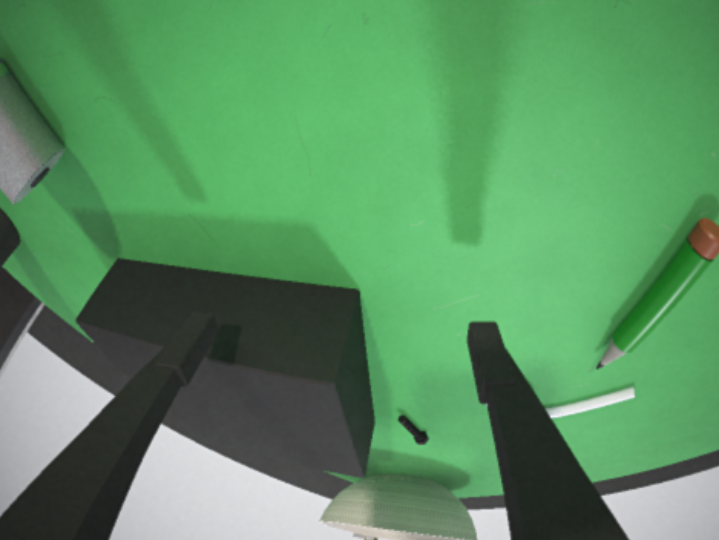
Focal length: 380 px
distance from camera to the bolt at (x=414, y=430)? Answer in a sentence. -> The distance between the lens and the bolt at (x=414, y=430) is 24.3cm.
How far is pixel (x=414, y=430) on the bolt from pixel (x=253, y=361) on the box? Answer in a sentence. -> Measured in 3D, the distance from pixel (x=414, y=430) on the bolt to pixel (x=253, y=361) on the box is 15.3cm.
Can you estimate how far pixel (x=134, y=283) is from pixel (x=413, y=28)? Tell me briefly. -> The distance from pixel (x=413, y=28) to pixel (x=134, y=283) is 16.1cm.
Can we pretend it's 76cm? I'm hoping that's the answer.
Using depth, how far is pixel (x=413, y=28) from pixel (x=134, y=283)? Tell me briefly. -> A string stretched from pixel (x=413, y=28) to pixel (x=134, y=283) would measure 16.1cm.
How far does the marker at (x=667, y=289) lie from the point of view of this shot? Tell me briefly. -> The marker at (x=667, y=289) is at a depth of 10.3cm.
